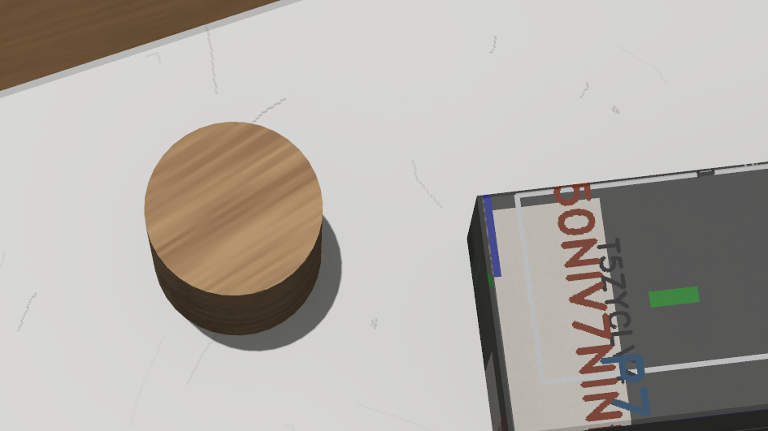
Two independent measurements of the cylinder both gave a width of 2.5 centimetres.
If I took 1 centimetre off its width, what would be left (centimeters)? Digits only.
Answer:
1.5
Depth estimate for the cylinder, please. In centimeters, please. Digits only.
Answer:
45.7
